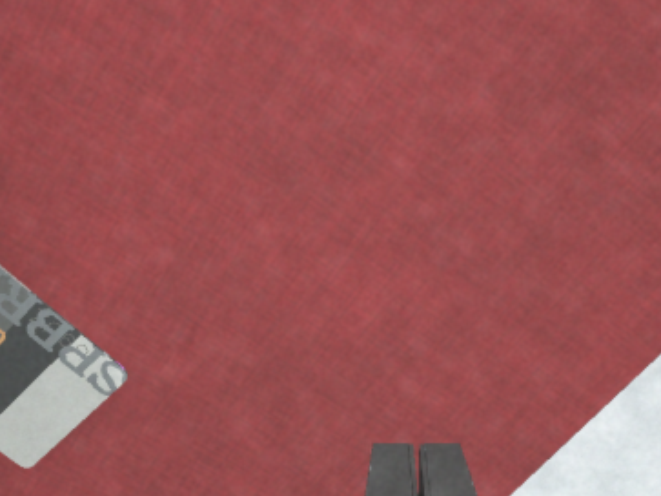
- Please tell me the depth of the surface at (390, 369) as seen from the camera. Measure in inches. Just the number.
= 6.8
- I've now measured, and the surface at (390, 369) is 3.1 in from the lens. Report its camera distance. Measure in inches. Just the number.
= 3.1
